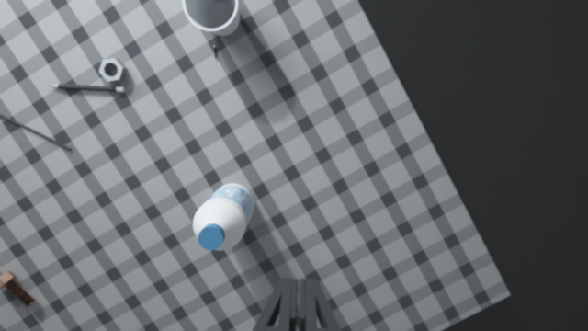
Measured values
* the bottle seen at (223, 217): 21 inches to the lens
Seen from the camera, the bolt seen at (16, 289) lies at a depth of 27.4 inches.
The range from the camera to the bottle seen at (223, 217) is 21 inches.
